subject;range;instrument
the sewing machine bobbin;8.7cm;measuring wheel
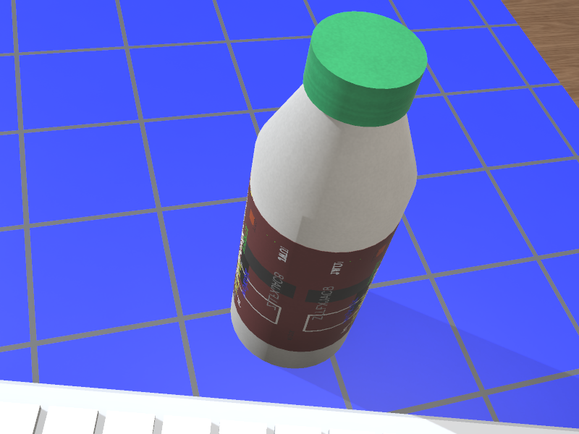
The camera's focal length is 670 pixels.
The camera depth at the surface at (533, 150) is 35.8cm.
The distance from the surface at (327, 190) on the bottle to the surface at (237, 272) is 7.5cm.
